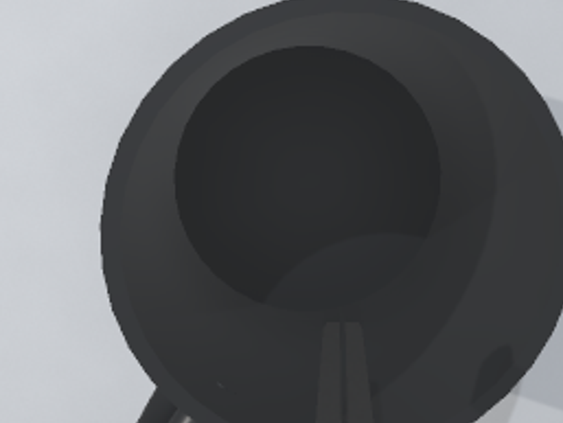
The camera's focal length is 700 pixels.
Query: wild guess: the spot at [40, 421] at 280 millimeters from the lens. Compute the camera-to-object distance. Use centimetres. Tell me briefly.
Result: Relative to the camera, the spot at [40, 421] sits at a depth of 20.1 cm.
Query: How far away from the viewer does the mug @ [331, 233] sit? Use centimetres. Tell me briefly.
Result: The distance between the lens and the mug @ [331, 233] is 19.2 cm.
